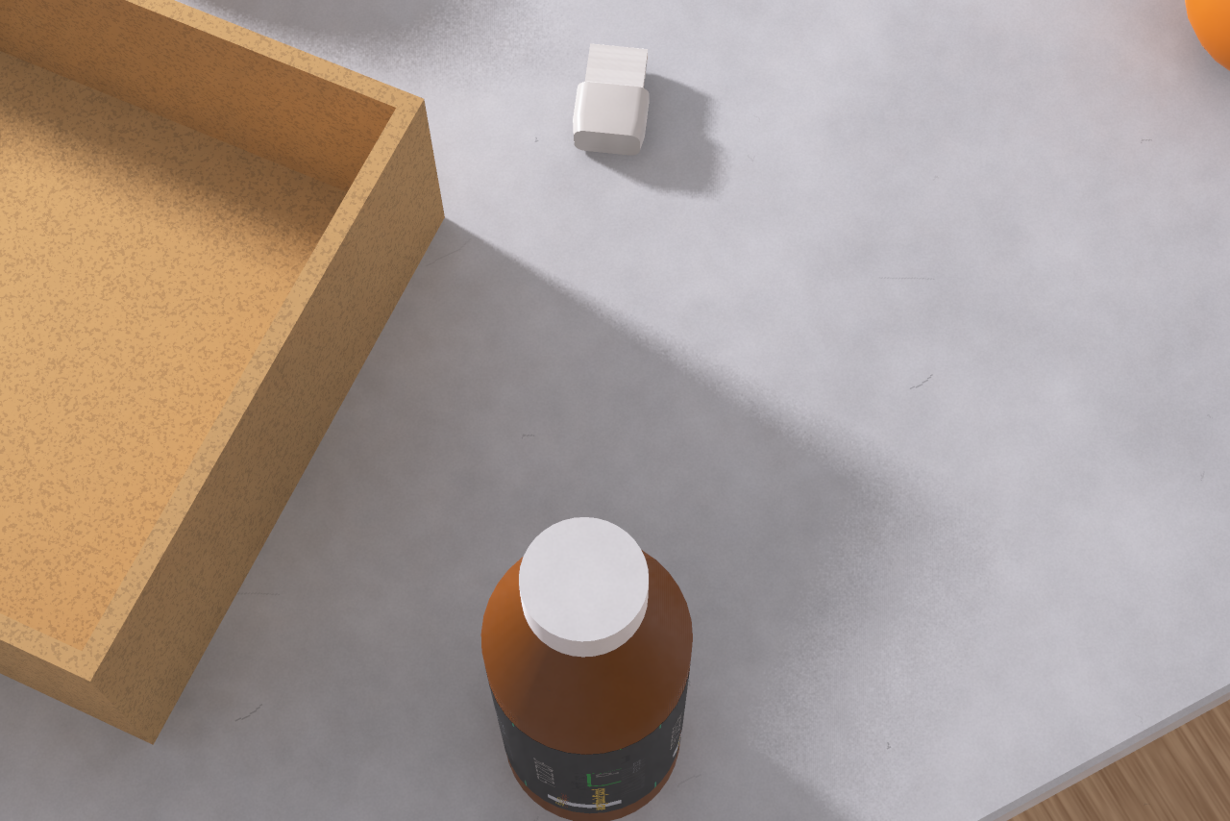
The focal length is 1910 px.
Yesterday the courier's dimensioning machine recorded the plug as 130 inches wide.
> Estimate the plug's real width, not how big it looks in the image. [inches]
I think there's been a mix-up: it looks like 1 inch, not 130 inches.
